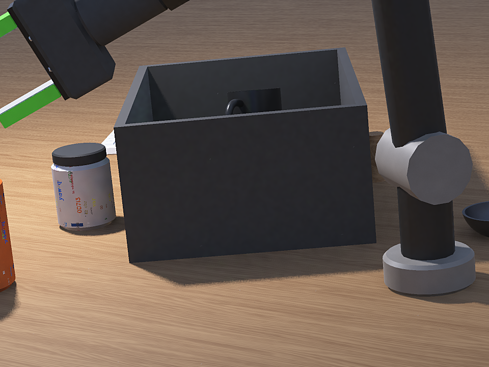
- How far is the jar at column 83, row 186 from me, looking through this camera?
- ~1.84 m.
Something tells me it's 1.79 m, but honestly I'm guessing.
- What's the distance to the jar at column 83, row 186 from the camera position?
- ~1.84 m.
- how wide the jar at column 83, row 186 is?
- ~0.08 m.
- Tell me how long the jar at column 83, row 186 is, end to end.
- ~0.12 m.
